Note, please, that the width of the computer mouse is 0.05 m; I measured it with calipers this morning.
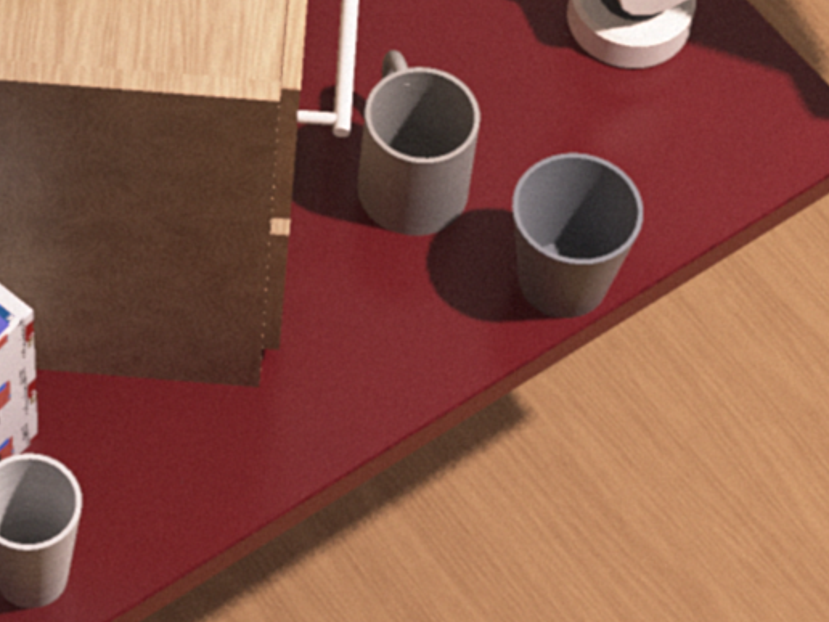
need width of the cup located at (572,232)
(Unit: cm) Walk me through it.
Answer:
Distance ~ 233.1 cm
Opposite edges: (516, 236), (635, 236)
Apparent size = 635 - 516 = 119 px
Focal length ~ 3480 px
Actual size = distance * apparent size / focal length = 233.1 * 119 / 3480 = 8.0 cm
